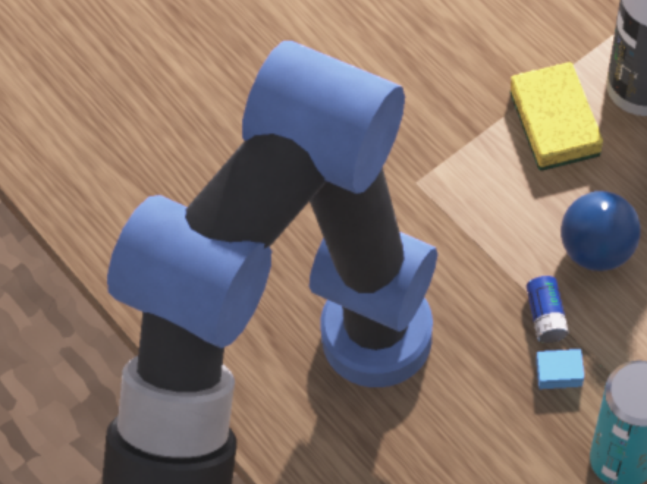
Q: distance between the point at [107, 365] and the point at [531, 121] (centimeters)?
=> 111.2
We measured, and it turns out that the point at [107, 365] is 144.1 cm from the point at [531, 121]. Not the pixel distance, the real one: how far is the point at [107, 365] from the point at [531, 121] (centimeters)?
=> 144.1
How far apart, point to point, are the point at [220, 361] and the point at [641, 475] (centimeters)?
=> 54.1
